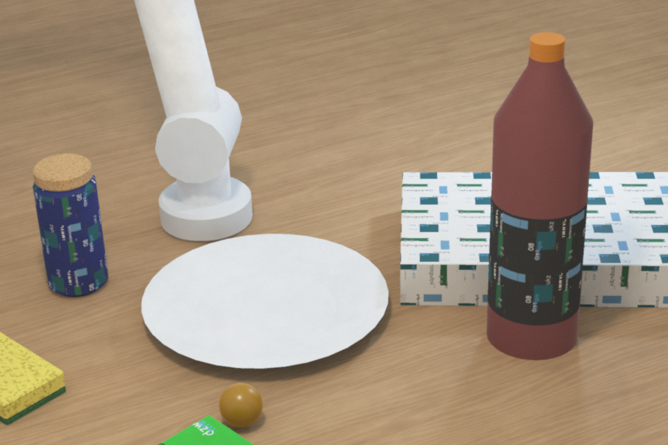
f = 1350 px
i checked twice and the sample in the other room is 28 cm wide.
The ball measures 4 cm across.
